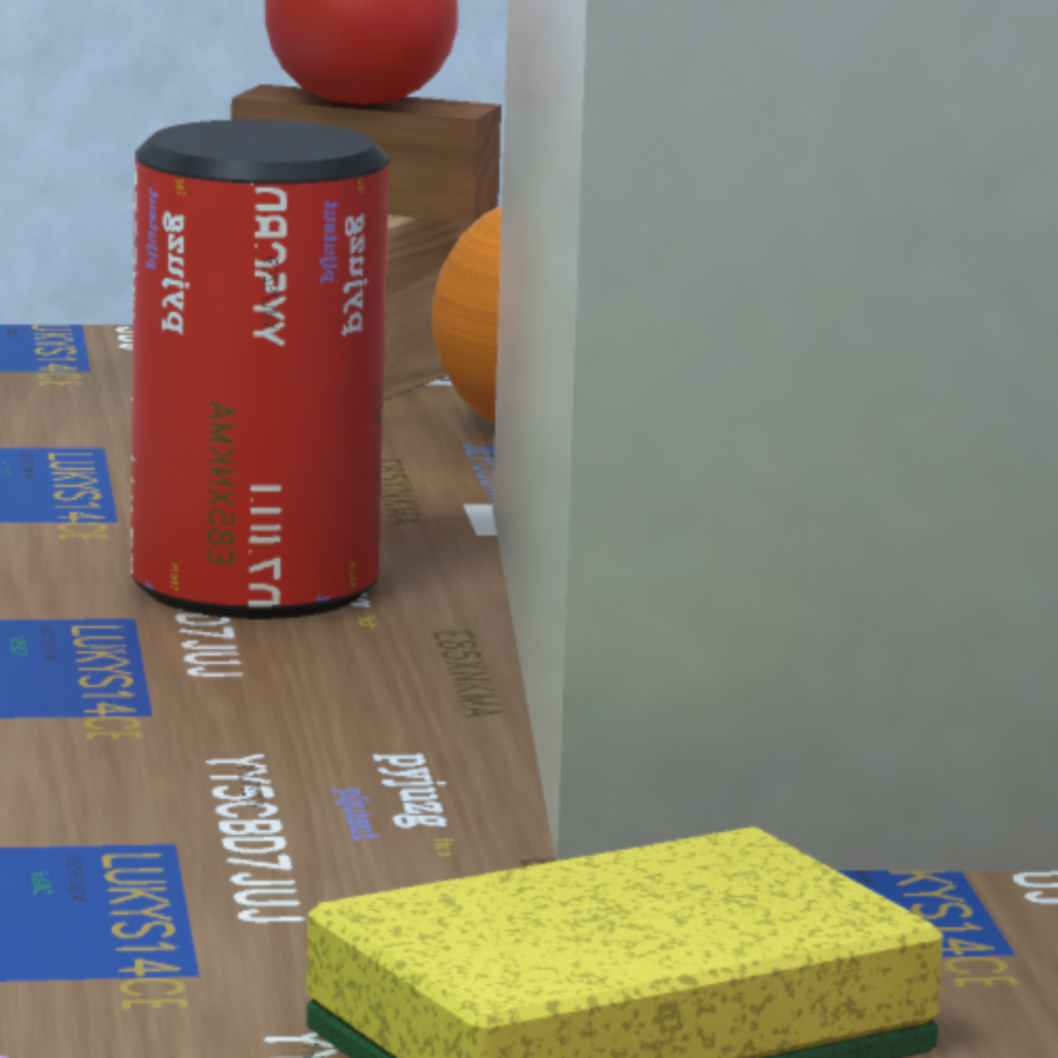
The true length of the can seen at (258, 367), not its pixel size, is 0.131 metres.
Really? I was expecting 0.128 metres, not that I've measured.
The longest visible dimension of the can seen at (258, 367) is 0.131 metres.
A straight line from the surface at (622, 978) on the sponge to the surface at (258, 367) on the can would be 0.332 metres long.
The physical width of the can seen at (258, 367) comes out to 0.065 metres.
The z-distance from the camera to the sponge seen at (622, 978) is 0.904 metres.
